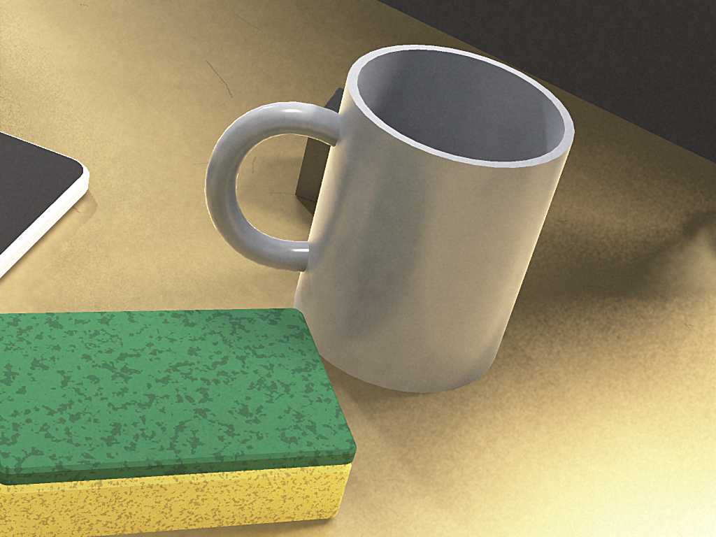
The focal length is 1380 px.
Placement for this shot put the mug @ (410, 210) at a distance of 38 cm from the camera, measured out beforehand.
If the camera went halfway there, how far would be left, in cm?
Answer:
19
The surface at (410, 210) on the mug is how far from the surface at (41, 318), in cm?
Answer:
10
